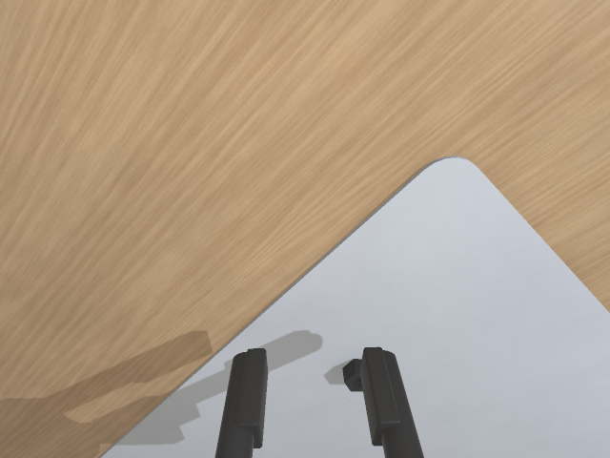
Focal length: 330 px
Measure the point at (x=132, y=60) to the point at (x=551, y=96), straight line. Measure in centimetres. 13 cm
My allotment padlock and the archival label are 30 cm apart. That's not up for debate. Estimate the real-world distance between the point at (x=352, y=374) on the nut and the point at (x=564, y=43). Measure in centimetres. 15 cm
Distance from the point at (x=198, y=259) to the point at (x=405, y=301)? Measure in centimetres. 9 cm
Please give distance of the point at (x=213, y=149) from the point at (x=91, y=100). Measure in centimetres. 4 cm
